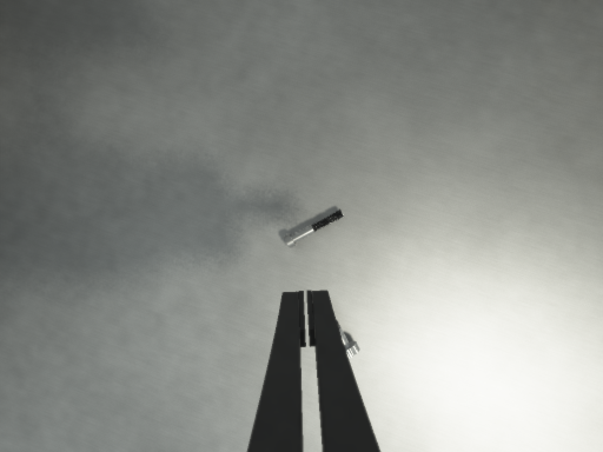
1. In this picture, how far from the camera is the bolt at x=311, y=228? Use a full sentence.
In camera coordinates, the bolt at x=311, y=228 has a depth of 21.6cm.
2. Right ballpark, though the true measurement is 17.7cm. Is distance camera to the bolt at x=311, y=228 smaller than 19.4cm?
yes
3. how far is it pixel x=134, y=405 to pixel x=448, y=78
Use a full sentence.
The segment joining pixel x=134, y=405 and pixel x=448, y=78 has a length of 23.7cm.
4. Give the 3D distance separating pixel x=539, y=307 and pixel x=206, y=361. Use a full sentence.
Taking depth into account, pixel x=539, y=307 and pixel x=206, y=361 are 17cm apart.
